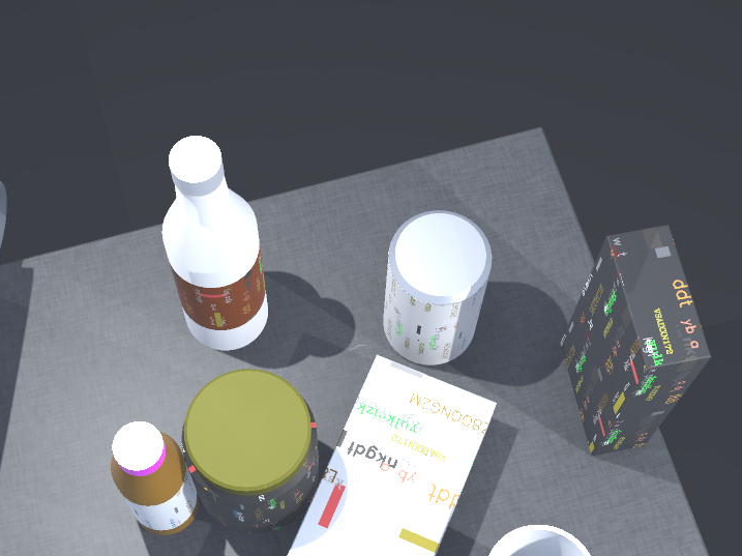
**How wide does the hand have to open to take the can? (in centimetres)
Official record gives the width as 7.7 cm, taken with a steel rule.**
7.7

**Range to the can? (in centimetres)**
102.6

